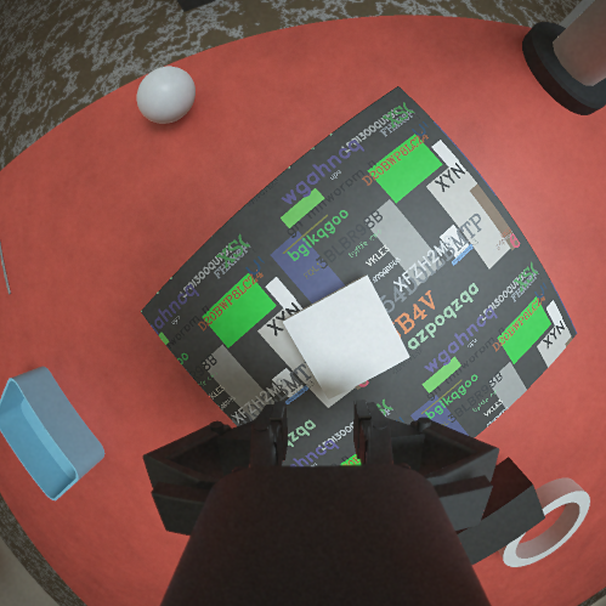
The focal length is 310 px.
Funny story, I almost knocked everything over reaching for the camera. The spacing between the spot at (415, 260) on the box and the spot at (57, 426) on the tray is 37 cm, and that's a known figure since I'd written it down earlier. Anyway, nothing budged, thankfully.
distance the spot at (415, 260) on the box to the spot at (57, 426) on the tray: 37 cm
